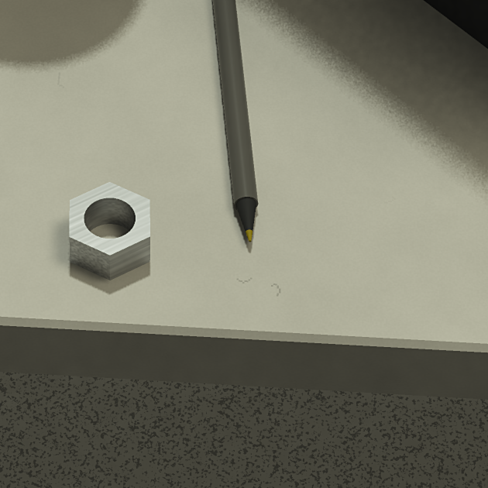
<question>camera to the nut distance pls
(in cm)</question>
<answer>82</answer>
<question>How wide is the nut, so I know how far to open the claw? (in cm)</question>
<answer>2.5</answer>
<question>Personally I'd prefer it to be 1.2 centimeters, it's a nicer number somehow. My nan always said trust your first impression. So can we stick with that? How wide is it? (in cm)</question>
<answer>2.5</answer>
